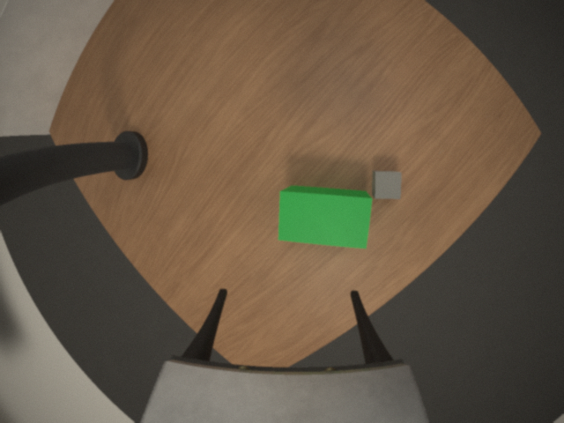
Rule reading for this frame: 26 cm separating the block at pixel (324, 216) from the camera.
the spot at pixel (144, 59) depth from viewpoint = 34 cm
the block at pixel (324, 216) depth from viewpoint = 26 cm
